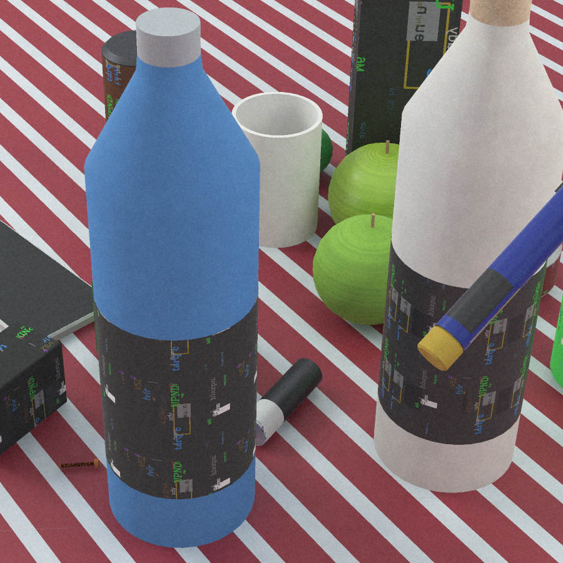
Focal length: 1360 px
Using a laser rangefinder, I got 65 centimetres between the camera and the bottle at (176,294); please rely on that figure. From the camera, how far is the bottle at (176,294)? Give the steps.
Depth ~ 65.0 cm (from the question)
No estimate is needed, so the answer is 65.0 cm.
